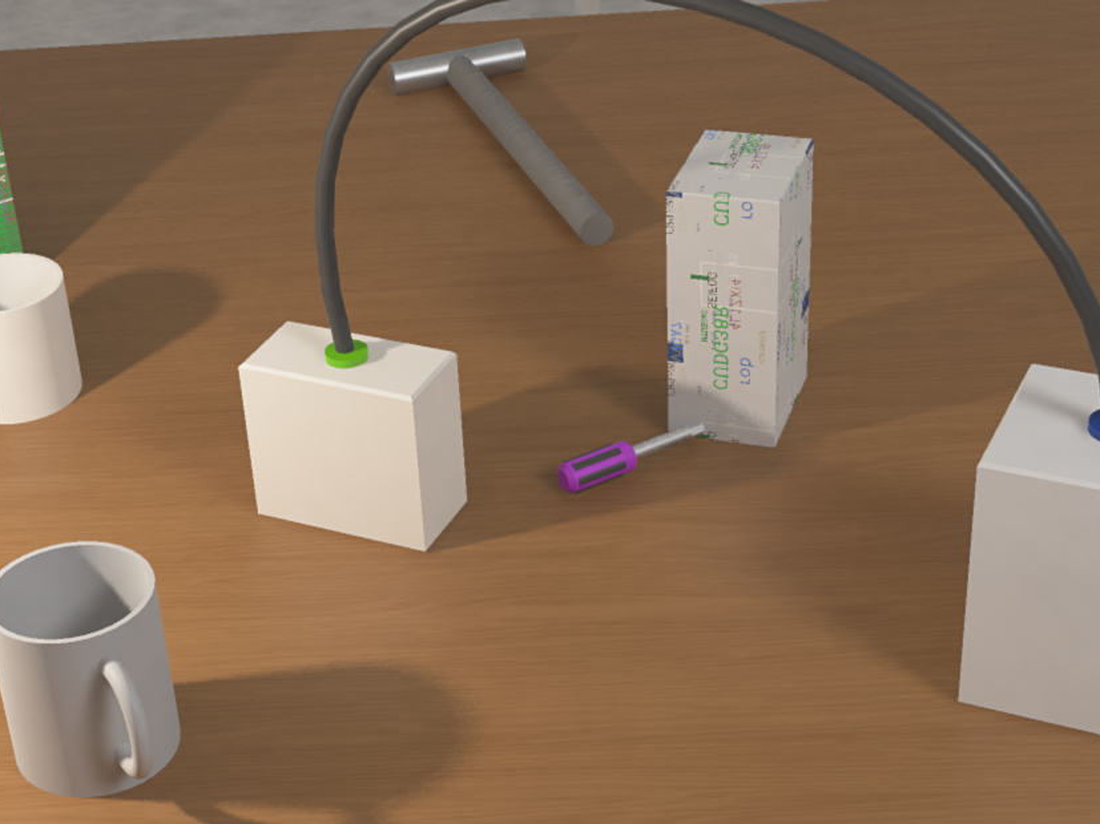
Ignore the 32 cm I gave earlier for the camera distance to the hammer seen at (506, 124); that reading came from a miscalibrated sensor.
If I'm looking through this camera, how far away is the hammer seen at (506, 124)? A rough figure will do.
Estimated at 170 cm.
